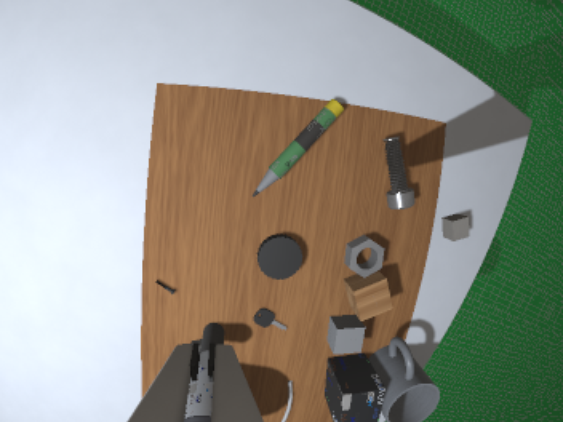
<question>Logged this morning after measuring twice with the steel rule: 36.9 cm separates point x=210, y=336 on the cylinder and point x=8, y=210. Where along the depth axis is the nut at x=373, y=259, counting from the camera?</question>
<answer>~49.4 cm</answer>
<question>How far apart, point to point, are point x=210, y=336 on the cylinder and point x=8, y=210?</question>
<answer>36.9 cm</answer>
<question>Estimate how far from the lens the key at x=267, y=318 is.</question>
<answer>~50.1 cm</answer>
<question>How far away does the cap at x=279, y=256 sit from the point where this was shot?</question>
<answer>~47.1 cm</answer>
